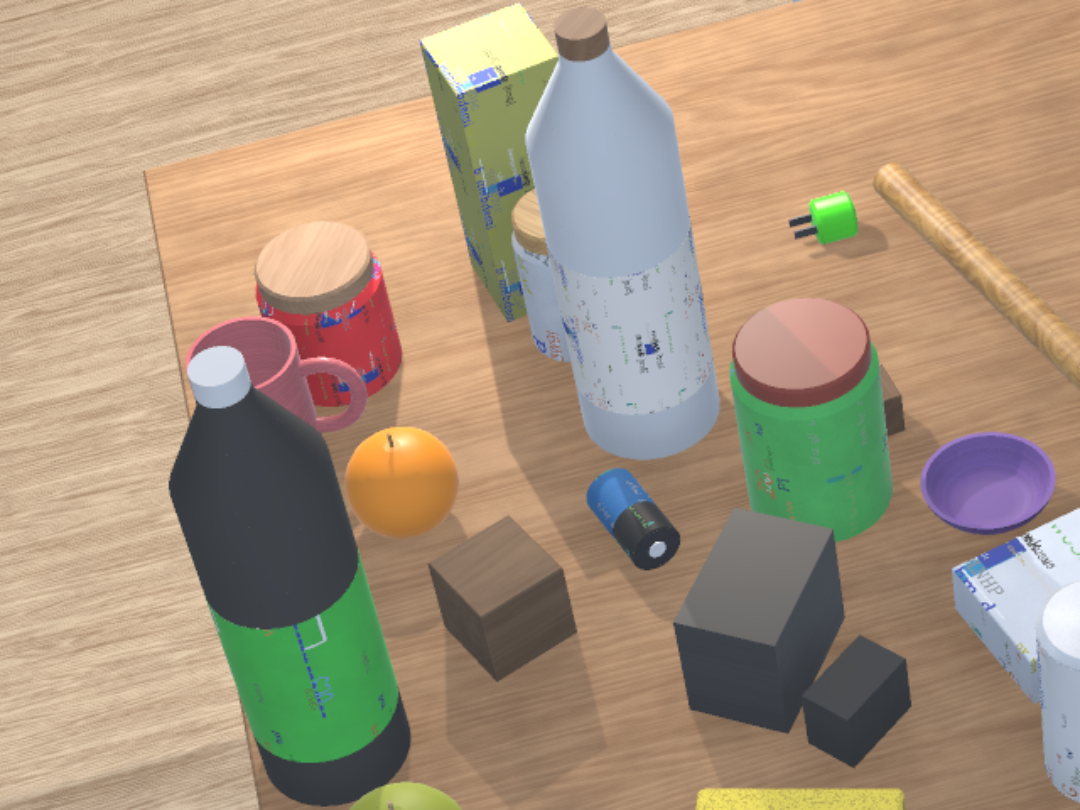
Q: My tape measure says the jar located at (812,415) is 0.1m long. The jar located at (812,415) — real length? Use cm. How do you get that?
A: Actual size = 10.0 cm, as given
No estimate is needed, so the answer is 10.0 cm.
